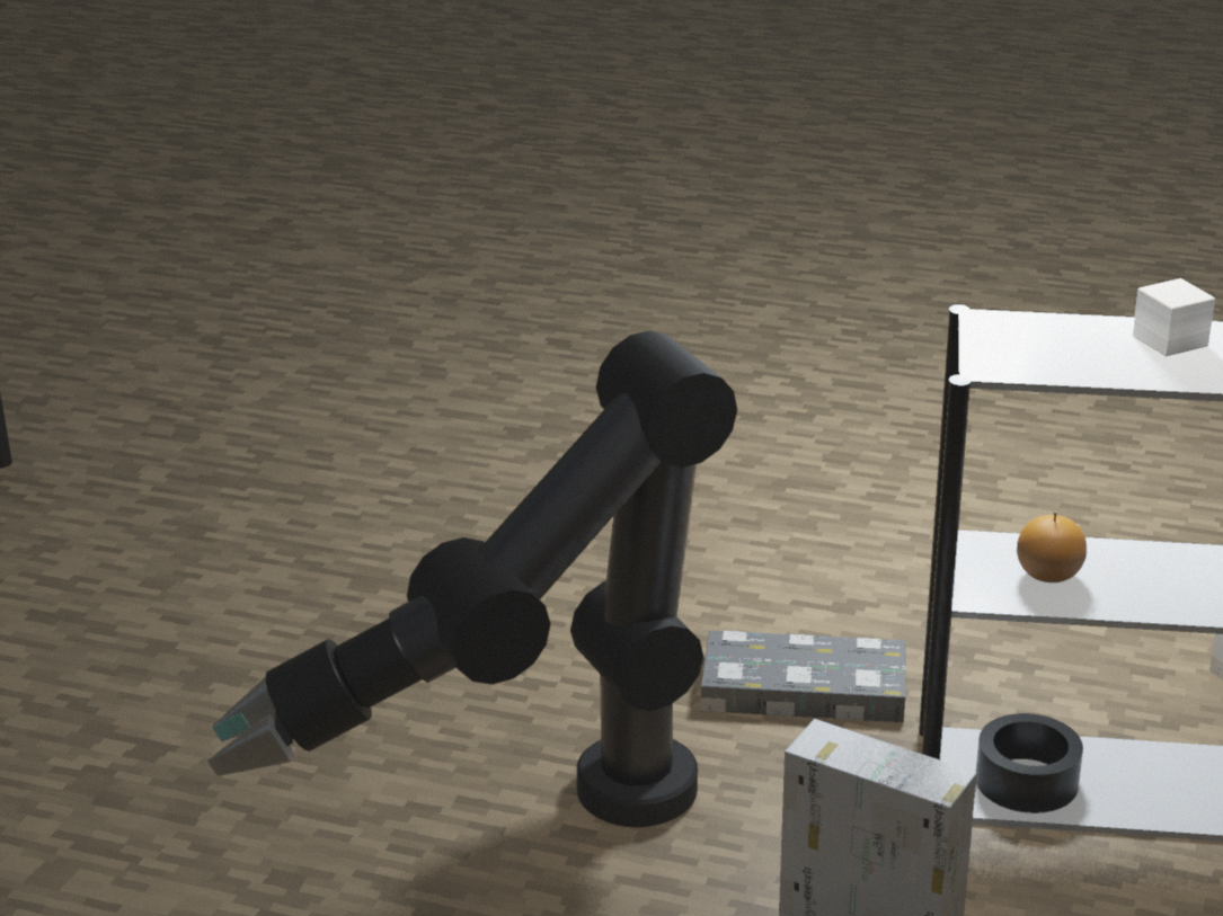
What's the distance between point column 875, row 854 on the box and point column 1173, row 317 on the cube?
0.55 meters

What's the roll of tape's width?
0.1 meters

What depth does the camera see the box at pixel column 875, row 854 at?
1.91 meters

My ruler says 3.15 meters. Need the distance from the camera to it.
3.15 meters

